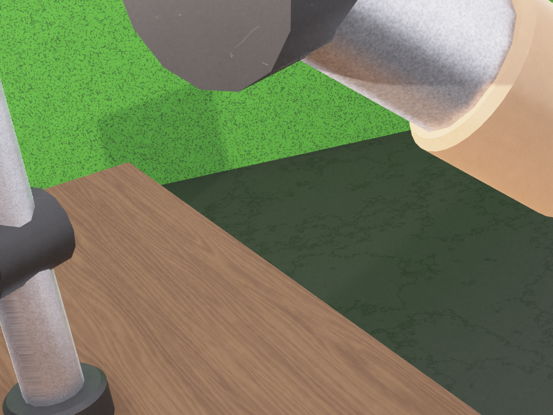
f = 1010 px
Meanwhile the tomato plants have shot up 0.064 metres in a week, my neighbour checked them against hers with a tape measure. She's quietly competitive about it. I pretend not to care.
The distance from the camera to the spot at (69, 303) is 1.008 metres.
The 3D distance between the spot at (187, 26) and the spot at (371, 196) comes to 2.879 metres.
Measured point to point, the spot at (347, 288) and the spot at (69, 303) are 1.657 metres apart.
